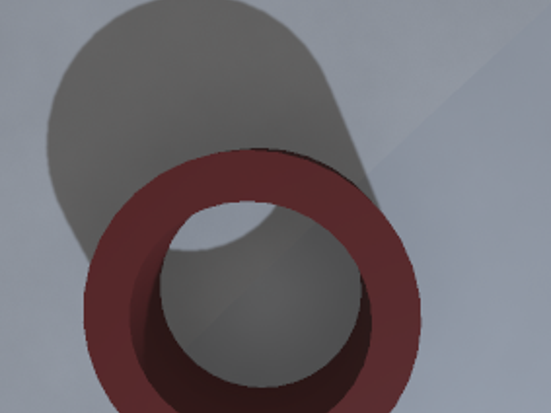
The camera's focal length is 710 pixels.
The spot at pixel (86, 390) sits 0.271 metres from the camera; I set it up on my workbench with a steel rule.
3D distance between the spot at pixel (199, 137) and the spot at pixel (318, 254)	0.062 metres
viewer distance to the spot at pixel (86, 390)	0.271 metres
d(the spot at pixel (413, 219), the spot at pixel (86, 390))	0.145 metres
